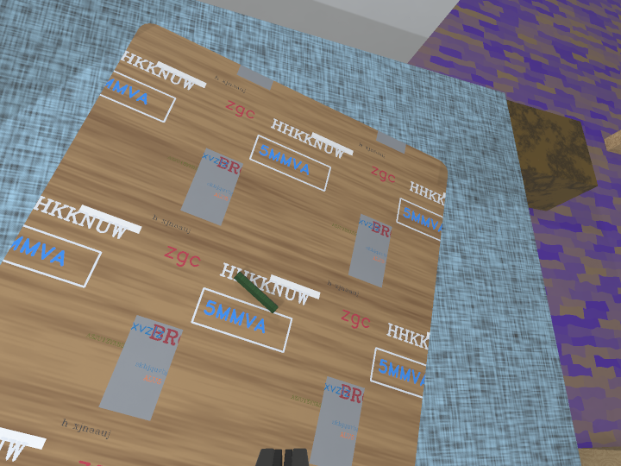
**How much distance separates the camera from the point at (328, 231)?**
Close to 41.6 centimetres.

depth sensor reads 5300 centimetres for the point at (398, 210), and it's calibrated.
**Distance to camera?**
5300 centimetres can't be right. It looks like about 45.5 centimetres.

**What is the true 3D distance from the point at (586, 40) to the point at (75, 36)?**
267.5 centimetres or so.

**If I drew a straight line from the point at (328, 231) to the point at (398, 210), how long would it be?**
Straight line: 8.3 centimetres.

